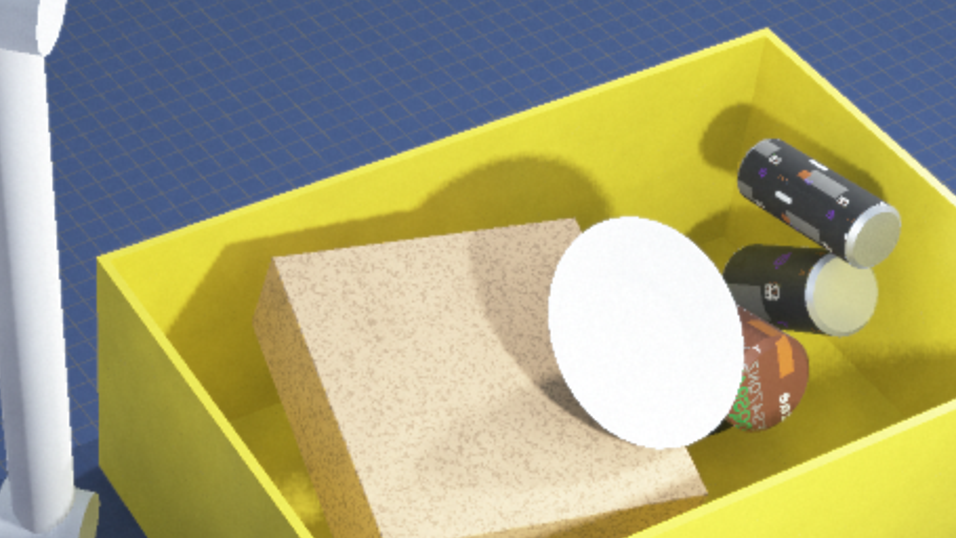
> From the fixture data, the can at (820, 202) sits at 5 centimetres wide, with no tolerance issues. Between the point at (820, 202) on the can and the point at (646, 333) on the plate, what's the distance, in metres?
It comes to 0.19 m.
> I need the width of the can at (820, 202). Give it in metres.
It's 0.05 m.
